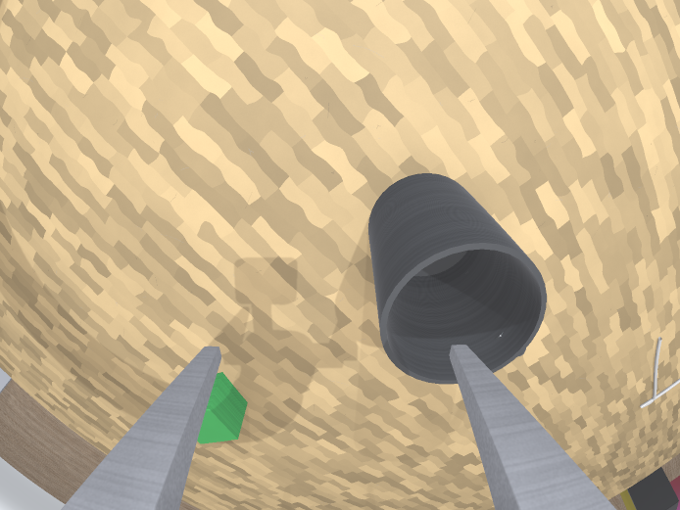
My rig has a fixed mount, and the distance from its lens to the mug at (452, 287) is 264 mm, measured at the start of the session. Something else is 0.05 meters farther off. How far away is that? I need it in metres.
0.314
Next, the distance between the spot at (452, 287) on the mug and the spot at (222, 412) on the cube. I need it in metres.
0.243
